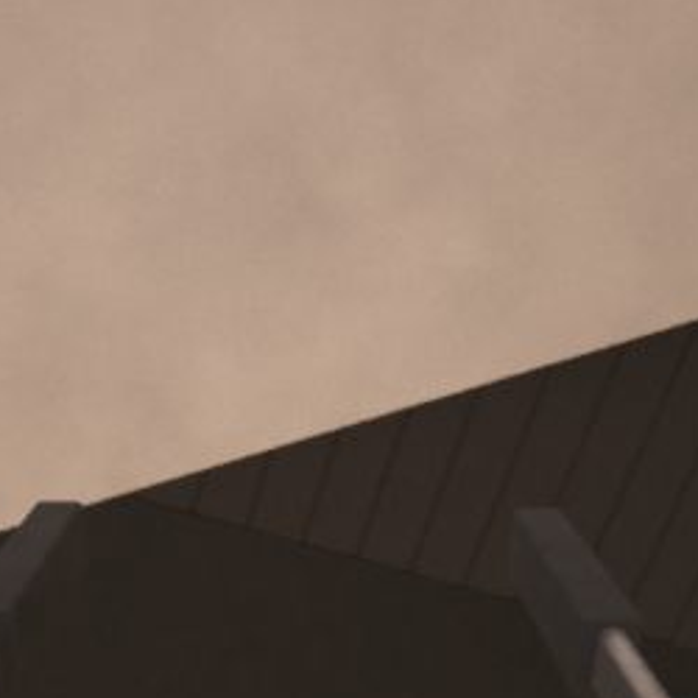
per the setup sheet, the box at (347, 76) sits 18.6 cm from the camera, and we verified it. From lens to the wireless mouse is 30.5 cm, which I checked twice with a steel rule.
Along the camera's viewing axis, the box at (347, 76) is 18.6 cm out.
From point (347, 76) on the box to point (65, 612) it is 112.6 cm.
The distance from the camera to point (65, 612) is 110.7 cm.
